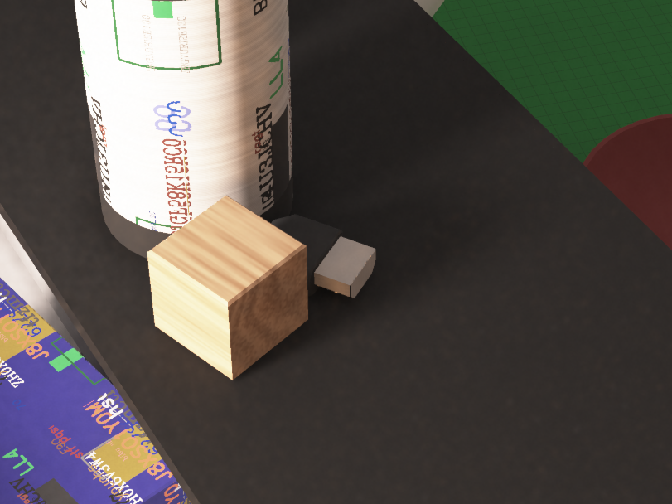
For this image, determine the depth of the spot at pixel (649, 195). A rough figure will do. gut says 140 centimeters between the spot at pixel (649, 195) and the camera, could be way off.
104 centimeters.
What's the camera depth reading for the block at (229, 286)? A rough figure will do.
56 centimeters.
